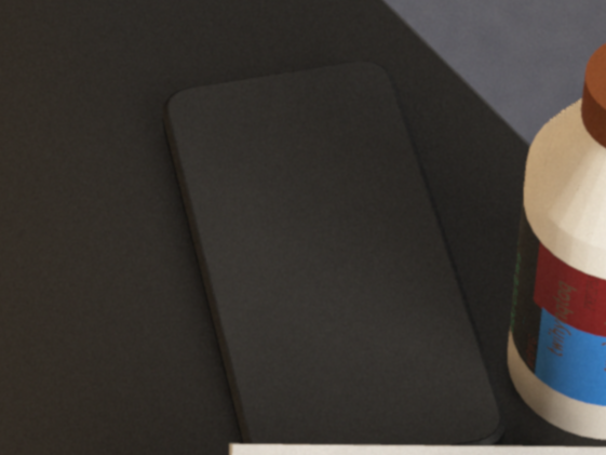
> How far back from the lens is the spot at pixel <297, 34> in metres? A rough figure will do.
0.8 meters
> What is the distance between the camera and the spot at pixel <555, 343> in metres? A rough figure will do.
0.68 meters
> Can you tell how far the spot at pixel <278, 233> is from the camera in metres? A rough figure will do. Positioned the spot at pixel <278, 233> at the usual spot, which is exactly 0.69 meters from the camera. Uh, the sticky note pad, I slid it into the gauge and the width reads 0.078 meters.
0.69 meters
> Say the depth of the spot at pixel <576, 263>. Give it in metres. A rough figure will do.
0.61 meters
